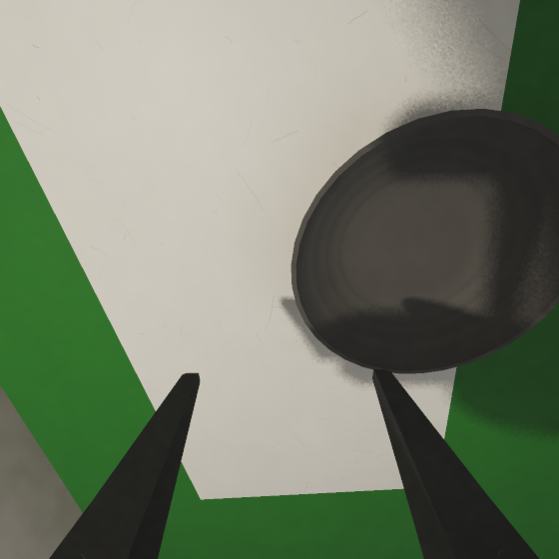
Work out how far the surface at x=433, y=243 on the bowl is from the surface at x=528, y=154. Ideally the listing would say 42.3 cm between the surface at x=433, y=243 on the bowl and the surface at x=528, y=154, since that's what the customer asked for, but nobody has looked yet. 6.7 cm
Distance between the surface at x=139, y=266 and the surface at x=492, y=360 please 29.1 cm
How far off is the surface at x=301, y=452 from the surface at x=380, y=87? 32.9 cm
